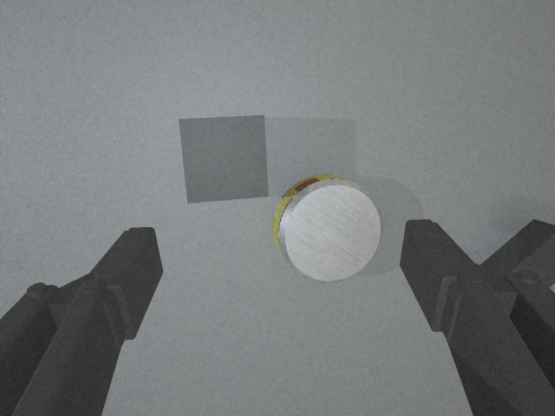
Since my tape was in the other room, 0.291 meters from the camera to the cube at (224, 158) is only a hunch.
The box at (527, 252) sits 0.334 meters from the camera.
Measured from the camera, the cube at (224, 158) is 0.241 meters away.
